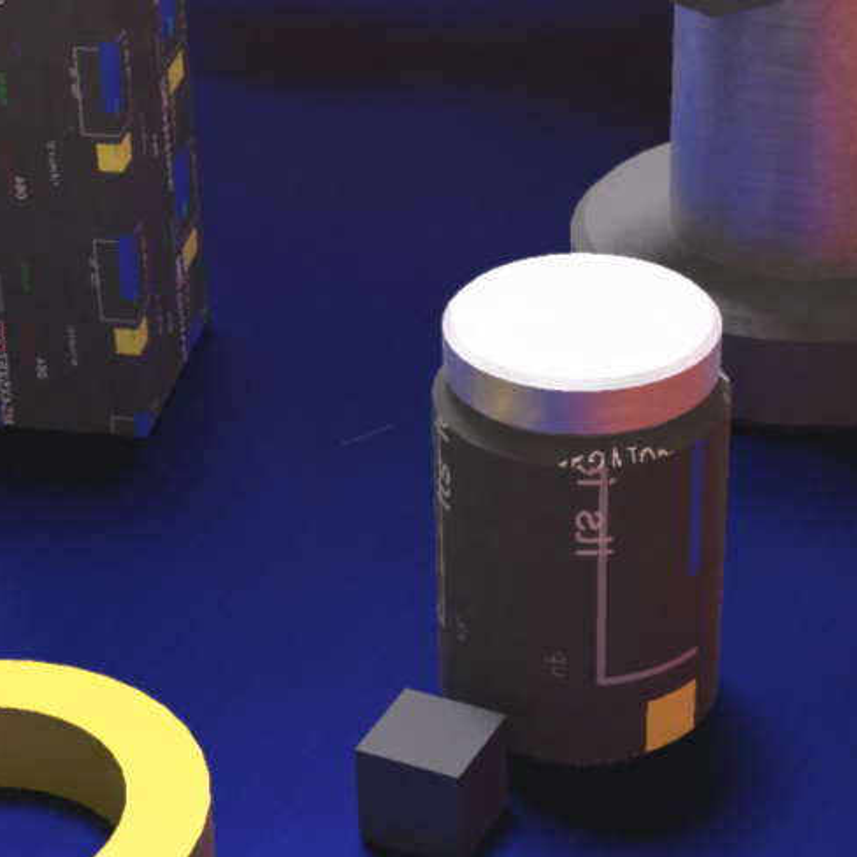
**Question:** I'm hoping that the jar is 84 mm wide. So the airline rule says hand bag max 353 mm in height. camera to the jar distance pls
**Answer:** Looks like 625 mm.

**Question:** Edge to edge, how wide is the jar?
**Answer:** Close to 67 mm.

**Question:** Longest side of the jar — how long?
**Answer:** Roughly 121 mm.

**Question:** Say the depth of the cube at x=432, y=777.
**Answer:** Looks like 632 mm.

